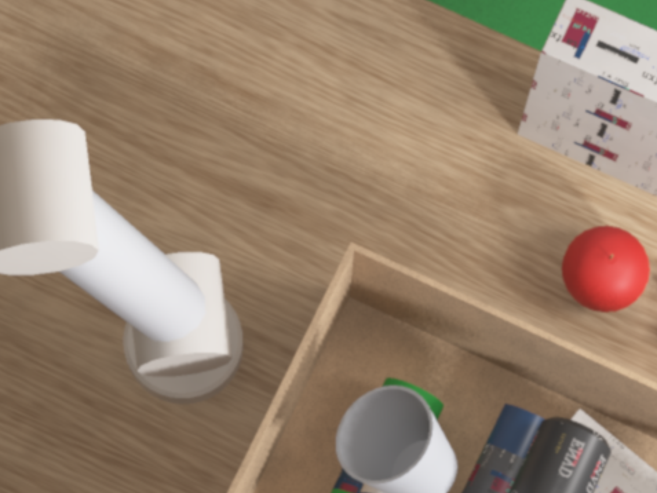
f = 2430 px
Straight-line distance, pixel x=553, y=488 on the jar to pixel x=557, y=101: 0.37m.
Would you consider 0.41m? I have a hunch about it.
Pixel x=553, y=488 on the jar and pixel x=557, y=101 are 0.37m apart.
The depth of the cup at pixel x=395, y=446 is 2.15m.
